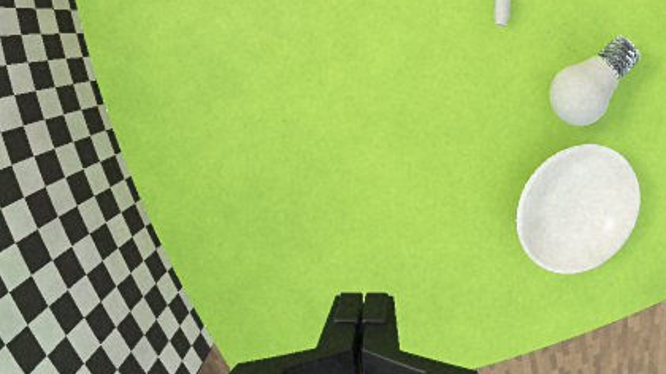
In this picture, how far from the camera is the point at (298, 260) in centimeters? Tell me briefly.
The distance between the lens and the point at (298, 260) is 34.9 centimetres.
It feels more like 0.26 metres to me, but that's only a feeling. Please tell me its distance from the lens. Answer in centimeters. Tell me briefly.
The z-distance from the camera to the point at (298, 260) is 34.9 centimetres.
